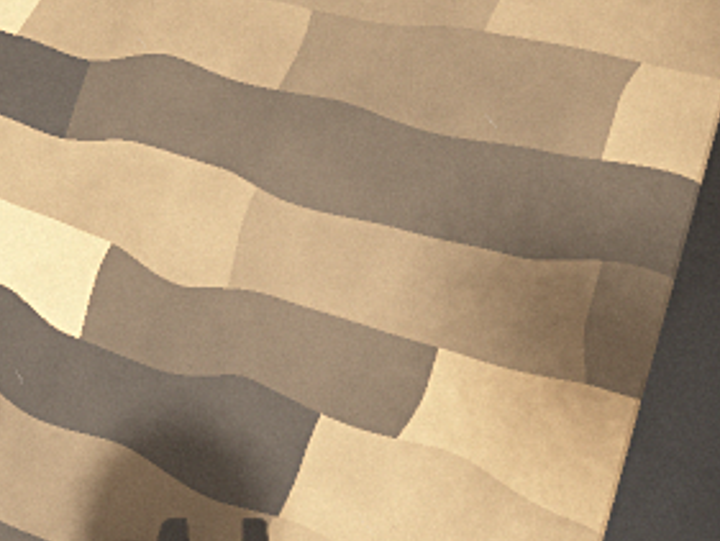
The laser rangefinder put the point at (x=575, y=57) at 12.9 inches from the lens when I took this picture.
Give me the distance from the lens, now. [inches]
12.9

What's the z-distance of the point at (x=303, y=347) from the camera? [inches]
12.9

